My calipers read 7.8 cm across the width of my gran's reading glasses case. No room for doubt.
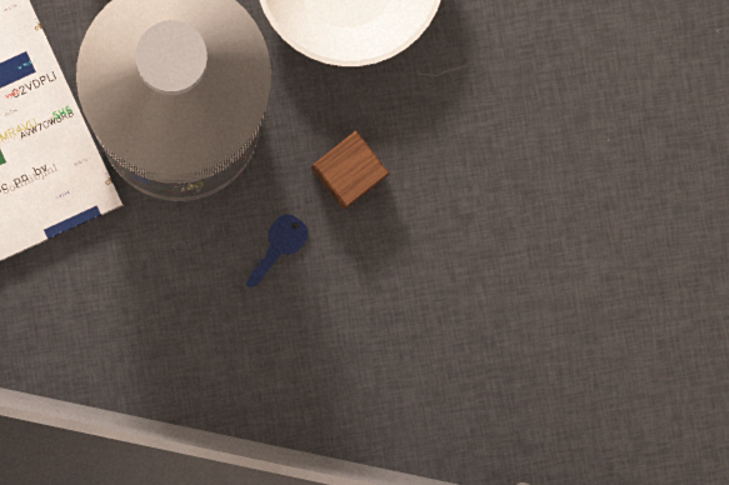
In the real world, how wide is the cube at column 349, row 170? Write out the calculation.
Distance ≈ 133.6 cm
Edge pixels: (327, 188), (372, 153)
Apparent span = √((372 − 327)² + (188 − 153)²) = 57 px
Focal length ≈ 2510 px
Physical span = distance × apparent span ÷ focal length = 133.6 × 57 ÷ 2510 = 3.0 cm
